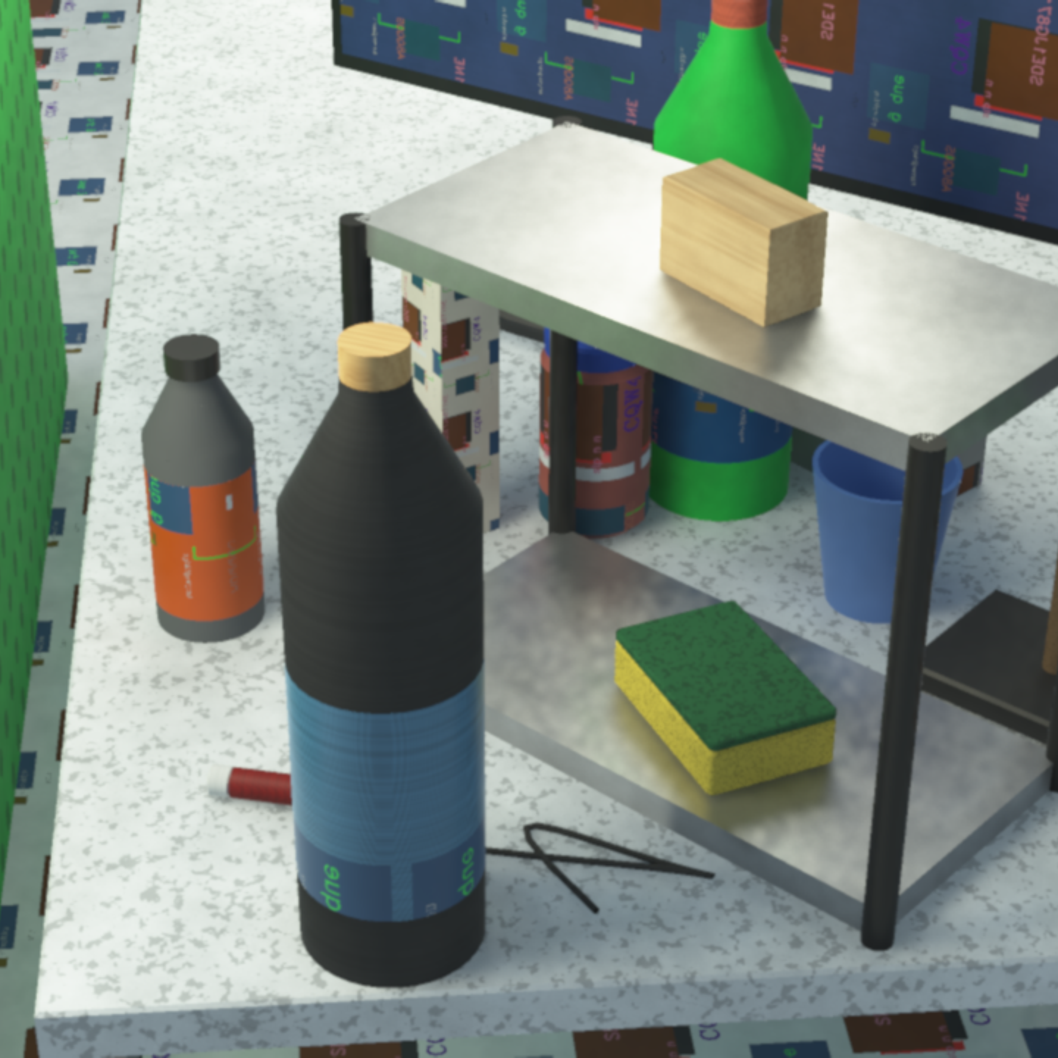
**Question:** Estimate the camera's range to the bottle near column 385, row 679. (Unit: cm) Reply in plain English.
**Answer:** 105.4cm from the camera.

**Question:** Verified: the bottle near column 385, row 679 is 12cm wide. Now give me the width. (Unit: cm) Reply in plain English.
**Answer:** Based on your figure, 12cm.

